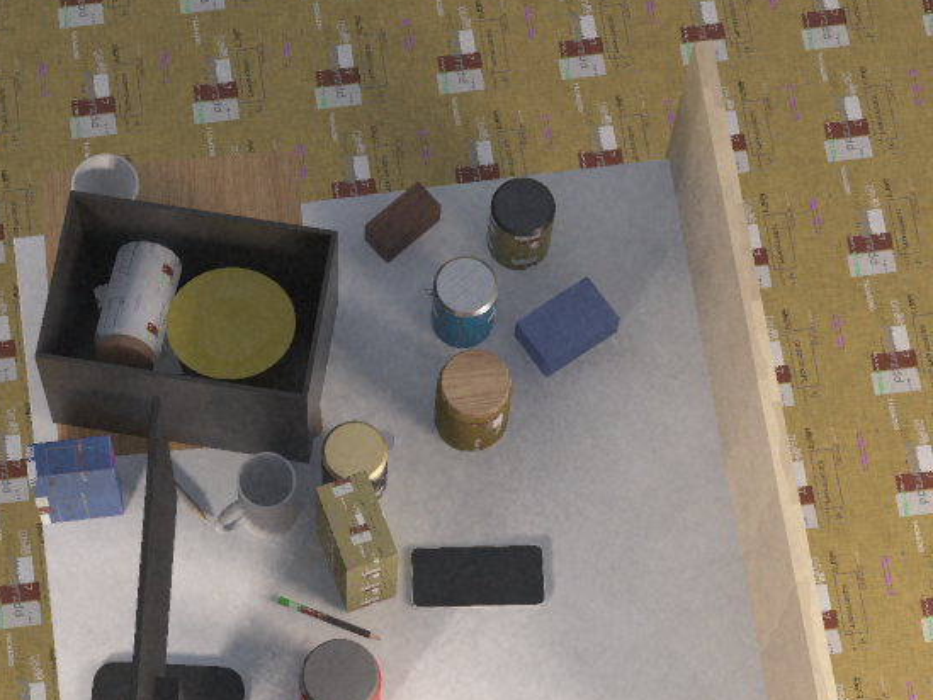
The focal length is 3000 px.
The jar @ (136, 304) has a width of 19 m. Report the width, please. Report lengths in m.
I think there's been a mix-up: it looks like 0.07 m, not 19 m.
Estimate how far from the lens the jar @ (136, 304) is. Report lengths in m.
Roughly 3.33 m from the viewpoint.
